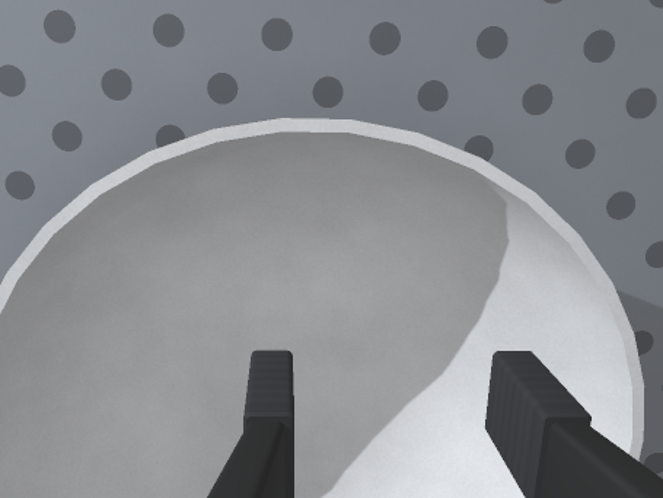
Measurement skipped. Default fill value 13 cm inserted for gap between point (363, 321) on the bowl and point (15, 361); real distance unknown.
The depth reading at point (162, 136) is 17 cm.
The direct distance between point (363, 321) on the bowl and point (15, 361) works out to 11 cm.
